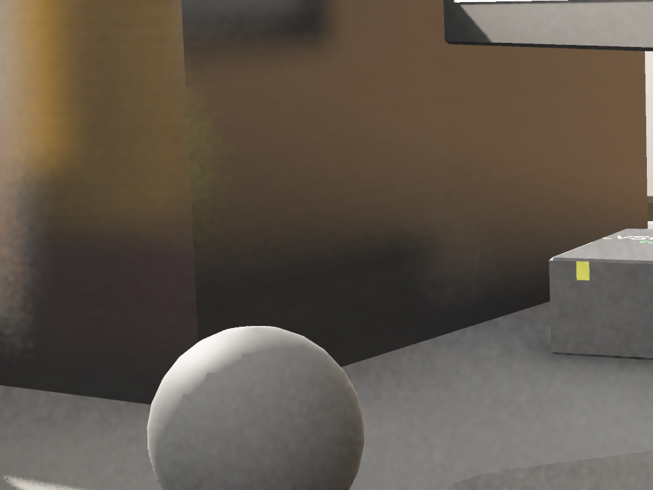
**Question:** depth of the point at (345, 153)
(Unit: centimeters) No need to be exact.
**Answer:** about 54 centimeters

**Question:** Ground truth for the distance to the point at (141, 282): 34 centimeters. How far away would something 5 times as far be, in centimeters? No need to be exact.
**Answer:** 170 centimeters

